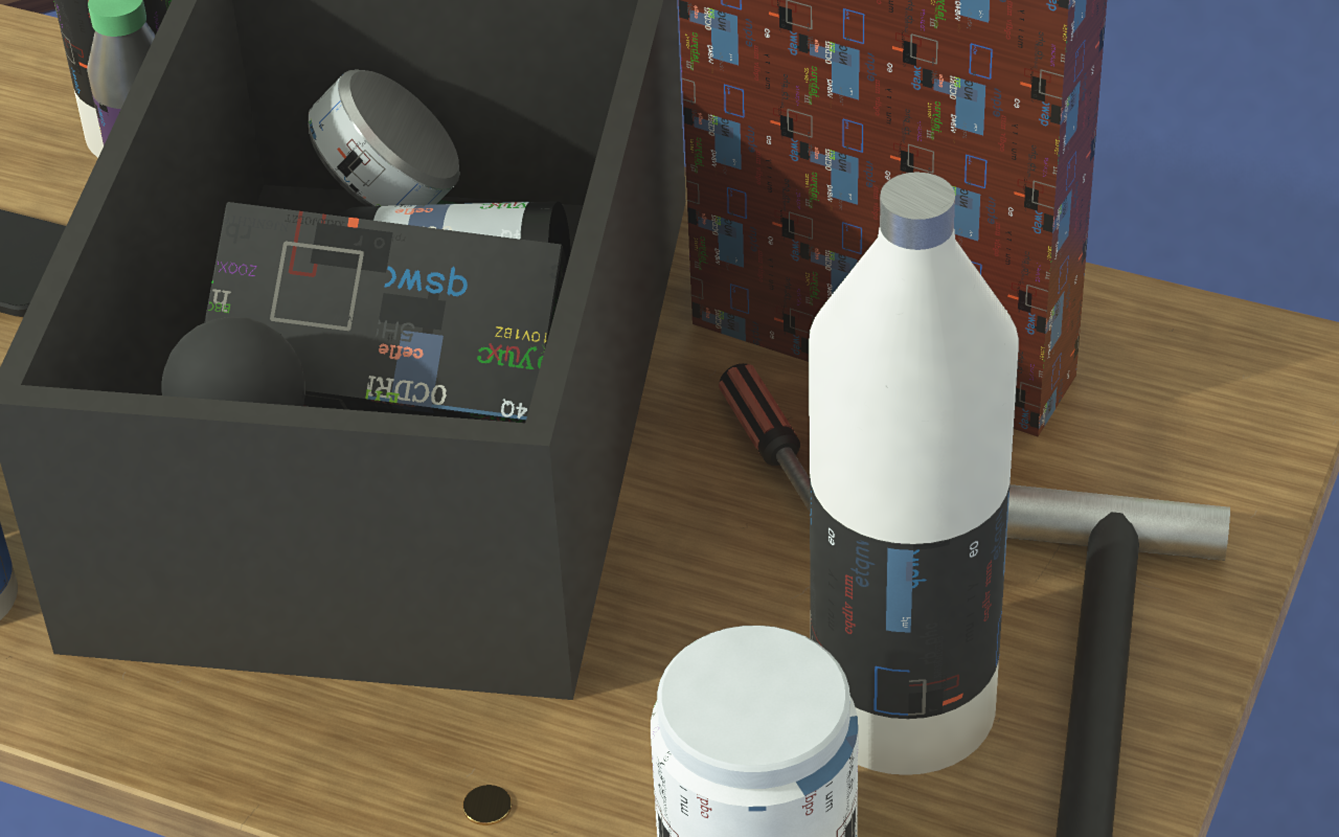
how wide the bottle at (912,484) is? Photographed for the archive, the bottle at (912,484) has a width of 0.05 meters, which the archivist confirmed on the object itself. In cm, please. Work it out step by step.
Actual size ≈ 5.0 cm (given)
Answer: 5.0 cm
